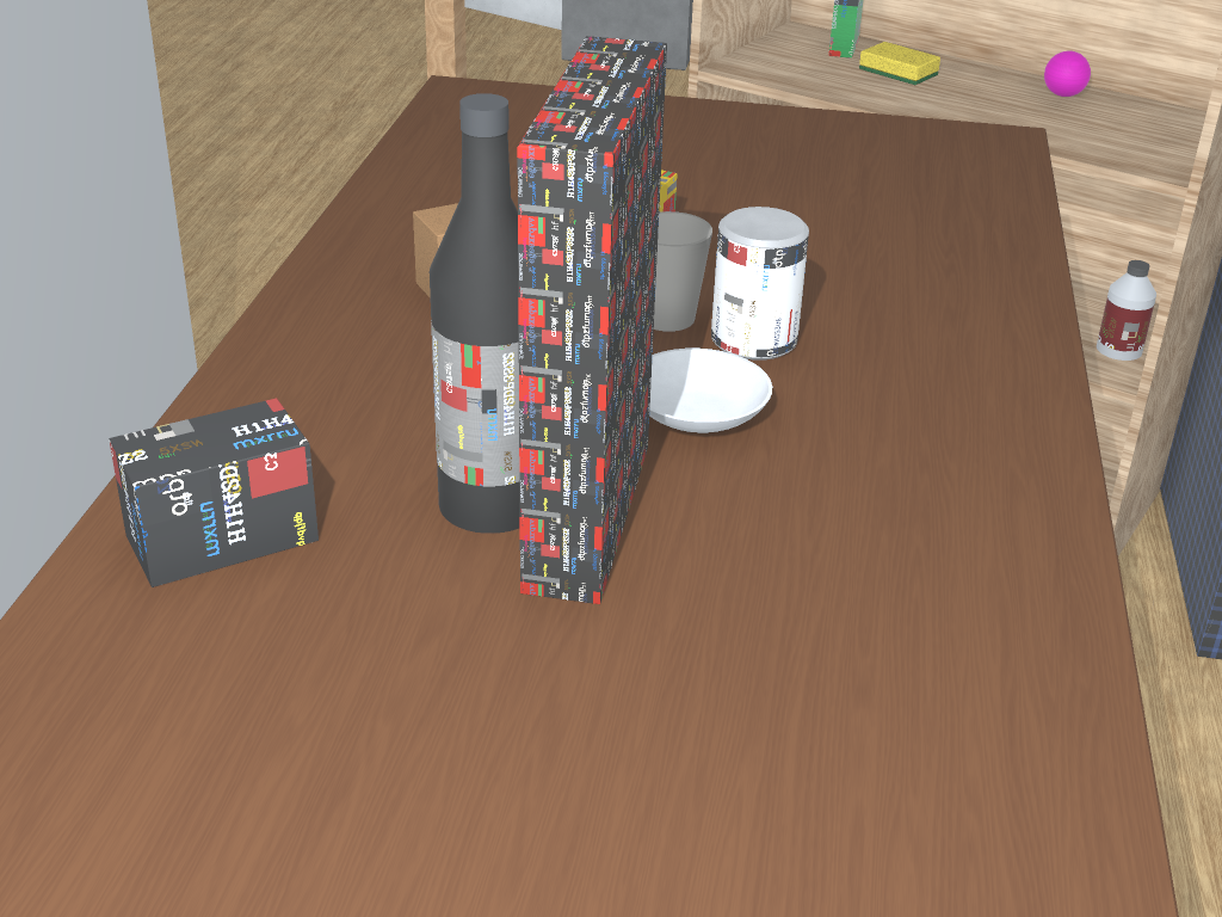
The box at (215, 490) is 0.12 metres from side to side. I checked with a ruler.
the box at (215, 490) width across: 0.12 metres
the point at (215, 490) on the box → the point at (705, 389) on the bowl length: 0.399 metres
